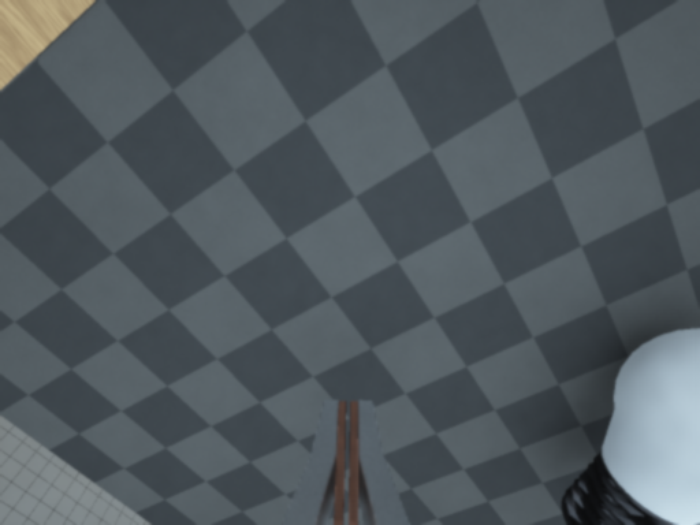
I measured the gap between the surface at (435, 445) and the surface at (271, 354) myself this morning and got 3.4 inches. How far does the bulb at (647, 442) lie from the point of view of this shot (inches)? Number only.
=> 5.1
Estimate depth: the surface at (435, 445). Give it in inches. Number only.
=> 7.3
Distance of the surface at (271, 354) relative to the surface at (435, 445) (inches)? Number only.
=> 3.4
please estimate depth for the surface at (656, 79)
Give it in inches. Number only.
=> 4.6
